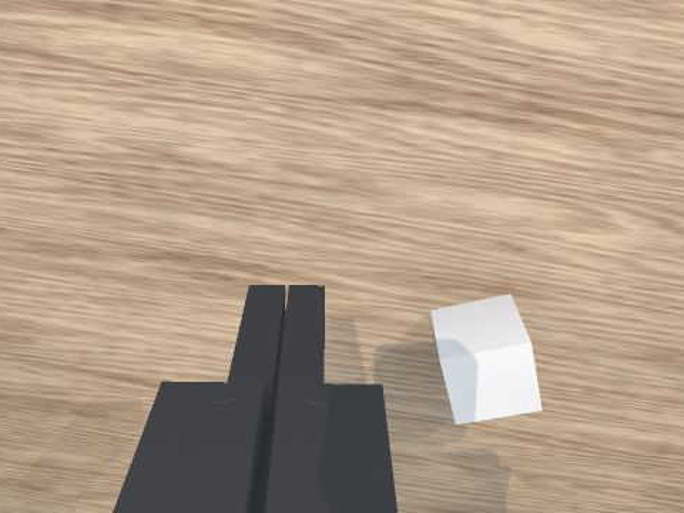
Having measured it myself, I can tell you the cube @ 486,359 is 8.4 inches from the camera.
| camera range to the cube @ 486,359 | 8.4 inches. |
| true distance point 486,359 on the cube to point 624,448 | 4.3 inches. |
